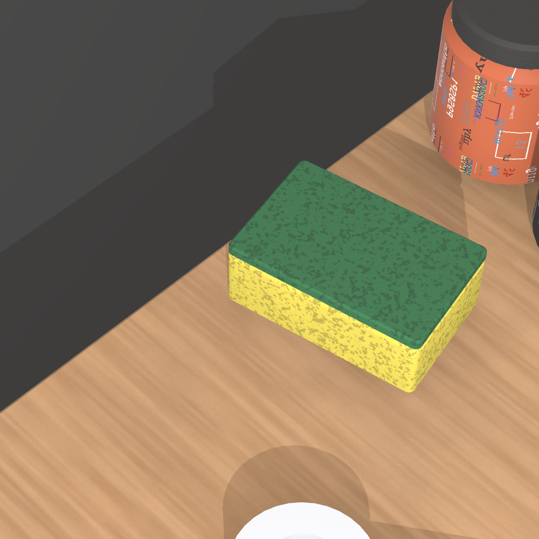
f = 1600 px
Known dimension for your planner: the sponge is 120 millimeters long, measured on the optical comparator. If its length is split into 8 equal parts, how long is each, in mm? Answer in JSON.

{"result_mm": 15}

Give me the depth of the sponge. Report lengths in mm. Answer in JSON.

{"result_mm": 791}

